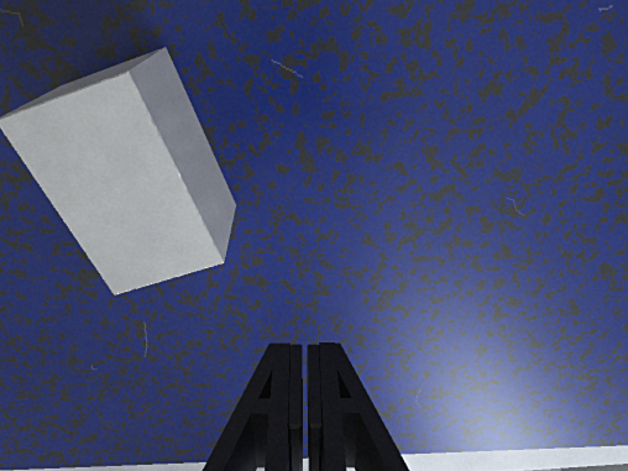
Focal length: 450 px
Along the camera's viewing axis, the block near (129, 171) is 11 cm out.
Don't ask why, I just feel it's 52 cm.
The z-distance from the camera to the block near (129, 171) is 11 cm.
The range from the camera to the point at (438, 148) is 15 cm.
